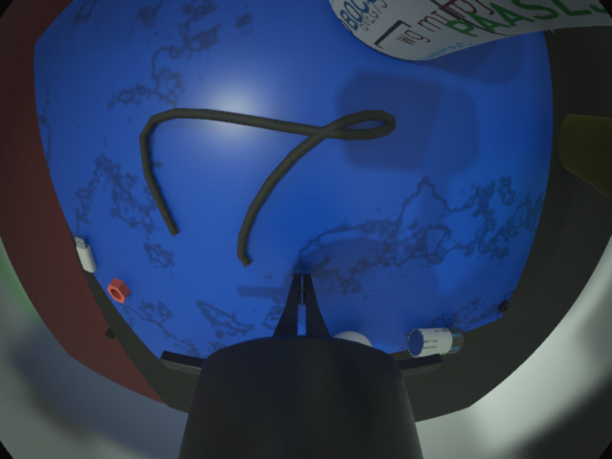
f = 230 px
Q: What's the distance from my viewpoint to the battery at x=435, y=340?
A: About 160mm.
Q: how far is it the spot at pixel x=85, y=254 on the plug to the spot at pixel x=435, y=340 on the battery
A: About 309mm.
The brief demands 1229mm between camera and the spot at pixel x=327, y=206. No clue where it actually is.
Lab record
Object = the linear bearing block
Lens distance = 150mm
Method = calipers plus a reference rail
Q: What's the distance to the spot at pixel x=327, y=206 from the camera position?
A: About 126mm.
